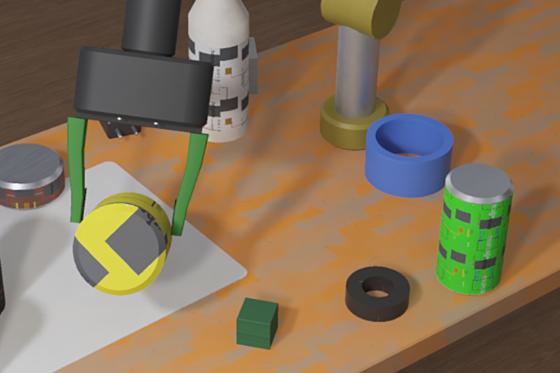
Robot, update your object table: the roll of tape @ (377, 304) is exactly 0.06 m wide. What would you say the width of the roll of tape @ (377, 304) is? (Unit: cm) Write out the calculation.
Physical span = 6.0 cm (your figure)
Answer: 6.0 cm
